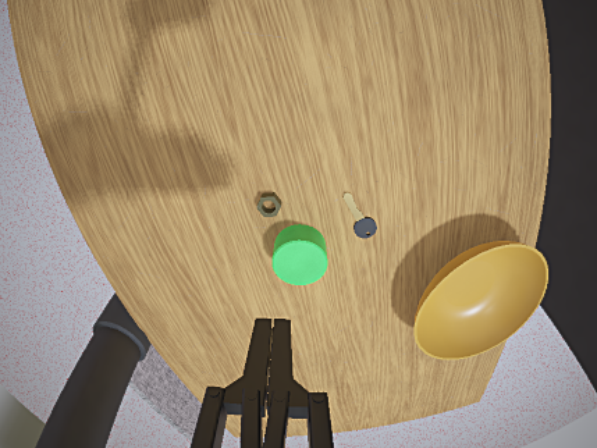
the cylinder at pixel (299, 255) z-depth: 10.4 inches
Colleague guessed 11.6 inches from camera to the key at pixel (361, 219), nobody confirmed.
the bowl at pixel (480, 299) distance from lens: 12.9 inches
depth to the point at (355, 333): 14.1 inches
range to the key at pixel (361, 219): 10.9 inches
